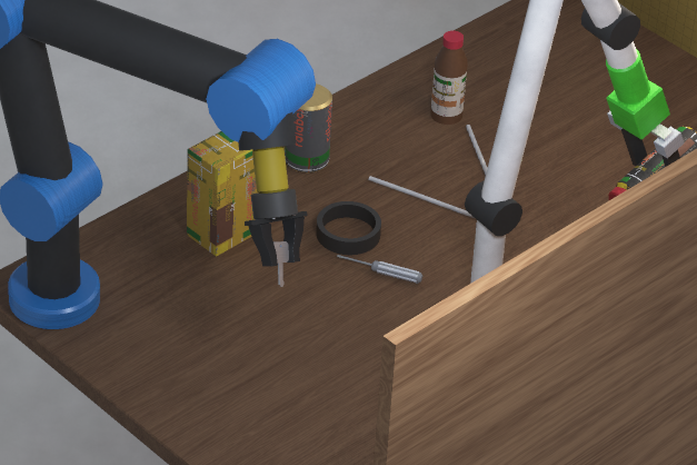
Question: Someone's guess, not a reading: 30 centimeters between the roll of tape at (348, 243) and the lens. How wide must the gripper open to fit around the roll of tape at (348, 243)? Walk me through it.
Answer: Distance ≈ 372.4 cm
Endpoints: (317, 228), (380, 228)
Size in pixels = 380 - 317 = 63 px
Focal length ≈ 2620 px
True size = distance * size in pixels / focal length = 372.4 * 63 / 2620 = 9.0 cm
